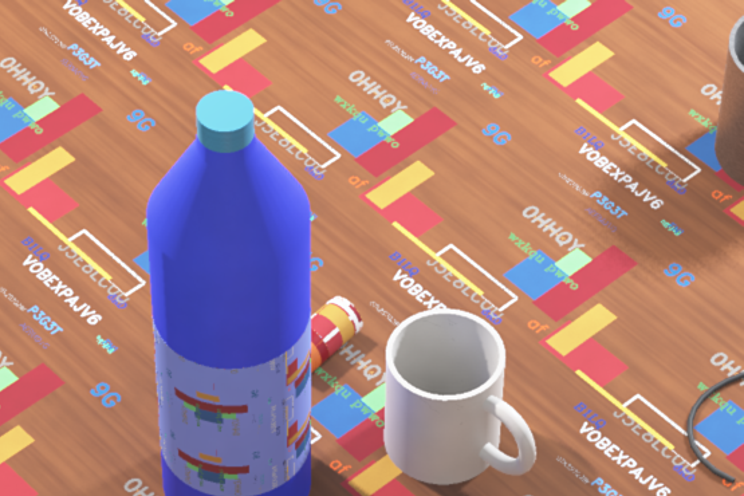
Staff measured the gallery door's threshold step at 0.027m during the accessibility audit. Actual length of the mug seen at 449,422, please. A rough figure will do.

0.1m

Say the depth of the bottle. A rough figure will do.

1.7m

